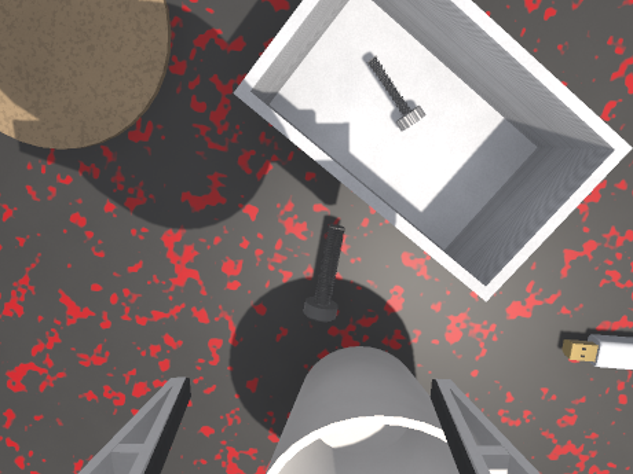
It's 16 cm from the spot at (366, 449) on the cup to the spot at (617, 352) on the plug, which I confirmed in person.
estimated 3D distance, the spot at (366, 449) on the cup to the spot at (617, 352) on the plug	16 cm.
